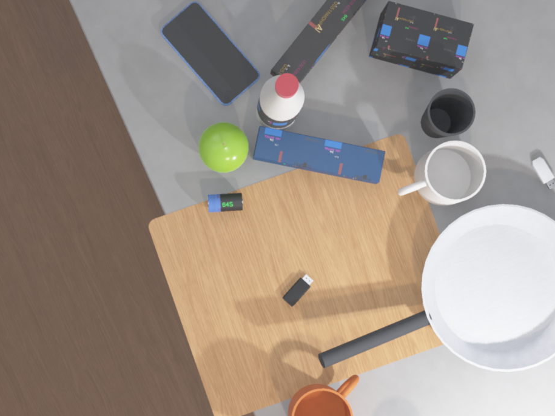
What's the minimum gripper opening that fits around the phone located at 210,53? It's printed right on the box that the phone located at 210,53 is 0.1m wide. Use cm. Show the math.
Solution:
Real size ≈ 10.0 cm (from the question)
No estimate is needed, so the answer is 10.0 cm.
